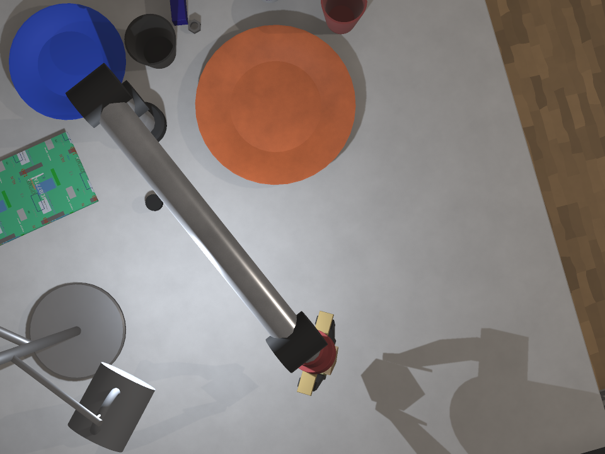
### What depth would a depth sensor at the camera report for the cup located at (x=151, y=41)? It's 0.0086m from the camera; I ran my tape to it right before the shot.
I think there's been a mix-up: it looks like 1.47m, not 0.0086m.

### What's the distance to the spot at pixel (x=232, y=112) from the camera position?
1.47m

